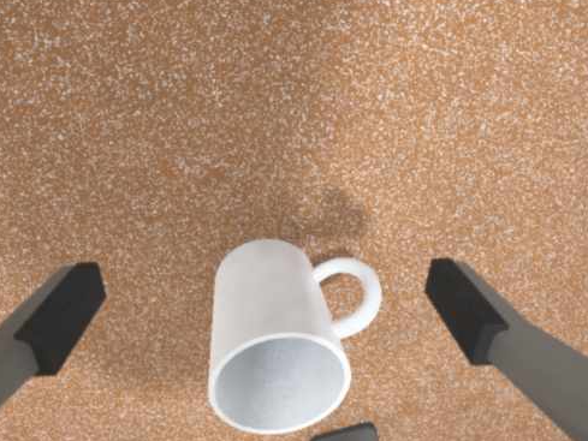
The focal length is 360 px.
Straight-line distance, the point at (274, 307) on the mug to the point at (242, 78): 13.5 centimeters.
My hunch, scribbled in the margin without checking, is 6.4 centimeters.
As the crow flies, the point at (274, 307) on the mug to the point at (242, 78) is 13.5 centimeters.
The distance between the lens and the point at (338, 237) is 27.1 centimeters.
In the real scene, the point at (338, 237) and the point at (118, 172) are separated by 16 centimeters, point to point.
